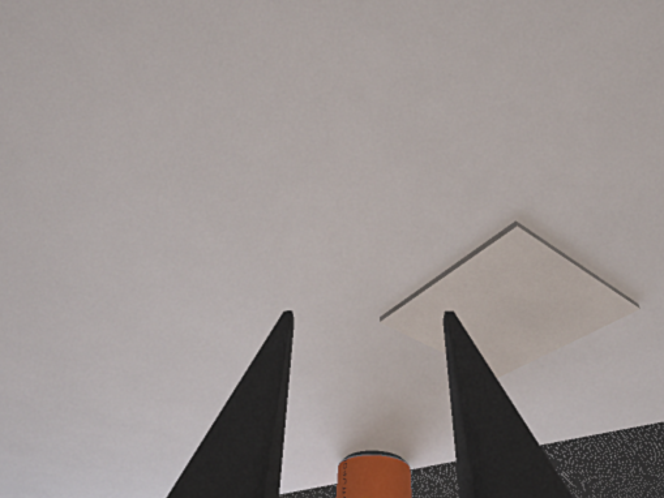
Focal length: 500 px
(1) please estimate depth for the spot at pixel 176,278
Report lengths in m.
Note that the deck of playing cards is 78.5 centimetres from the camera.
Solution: 0.222 meters
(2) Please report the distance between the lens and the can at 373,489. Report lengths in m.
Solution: 0.332 meters
